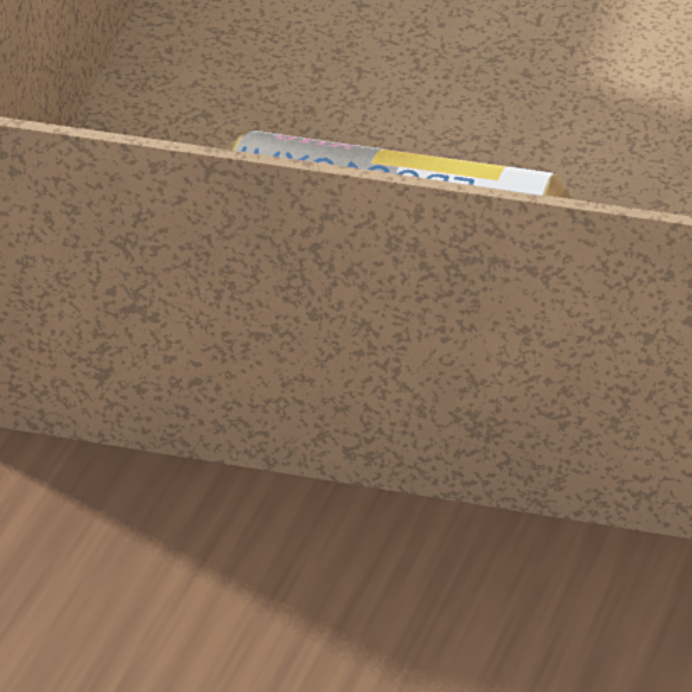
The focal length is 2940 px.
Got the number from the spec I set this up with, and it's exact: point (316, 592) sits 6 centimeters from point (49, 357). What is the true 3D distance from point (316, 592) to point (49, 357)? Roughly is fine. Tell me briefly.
The segment joining point (316, 592) and point (49, 357) has a length of 6 centimeters.

